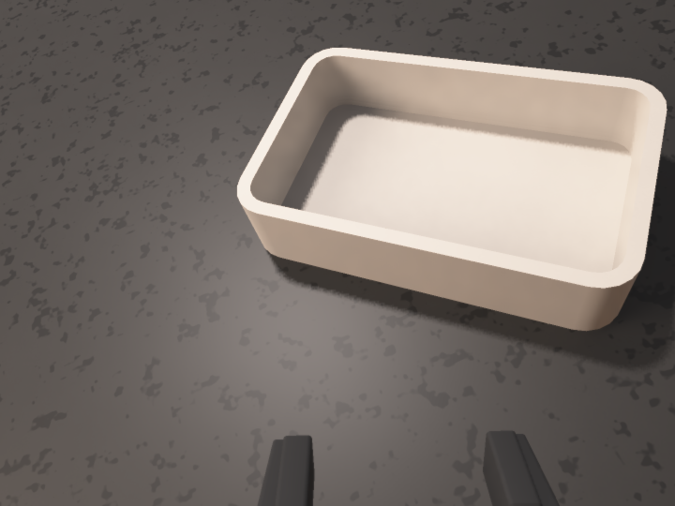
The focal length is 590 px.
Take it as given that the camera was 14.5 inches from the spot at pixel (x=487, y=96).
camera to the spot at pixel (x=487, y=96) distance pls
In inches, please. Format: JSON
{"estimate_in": 14.5}
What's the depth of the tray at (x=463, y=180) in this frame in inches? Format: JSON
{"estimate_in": 14.5}
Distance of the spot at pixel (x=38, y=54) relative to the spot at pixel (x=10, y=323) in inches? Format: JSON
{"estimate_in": 11}
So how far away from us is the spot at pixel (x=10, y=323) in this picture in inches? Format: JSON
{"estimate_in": 14.9}
